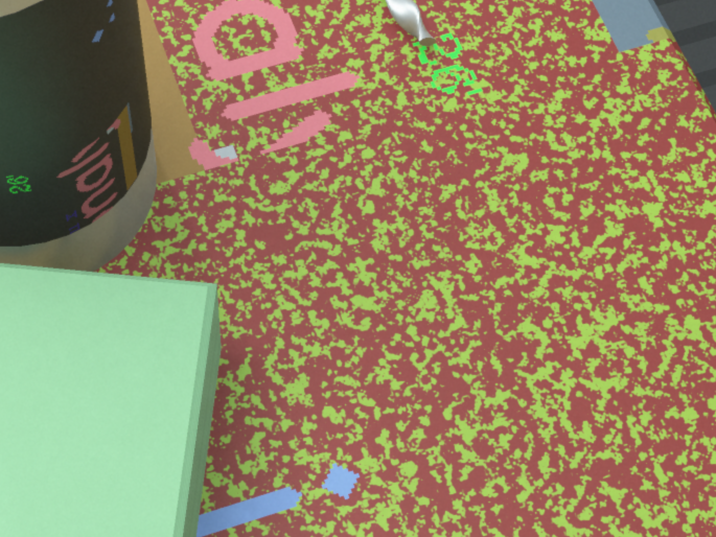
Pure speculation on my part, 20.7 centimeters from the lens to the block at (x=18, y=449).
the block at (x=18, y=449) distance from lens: 21.3 centimeters
